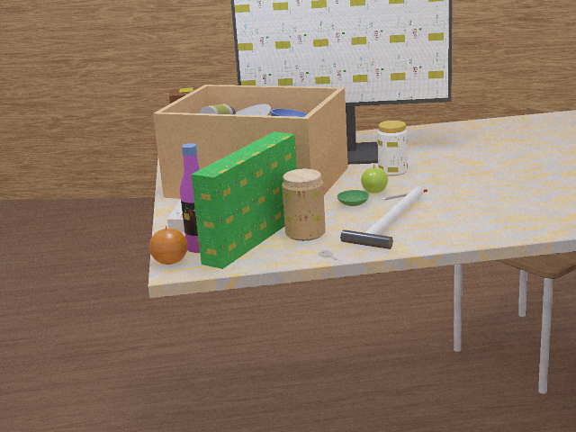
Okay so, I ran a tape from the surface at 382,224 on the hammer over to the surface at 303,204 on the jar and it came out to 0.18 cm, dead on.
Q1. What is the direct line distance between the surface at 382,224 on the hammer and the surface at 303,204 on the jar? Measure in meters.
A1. About 0.18 metres, going by the photo. Is 0.18 cm a typo?

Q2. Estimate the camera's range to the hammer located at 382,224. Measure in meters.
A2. 1.85 metres

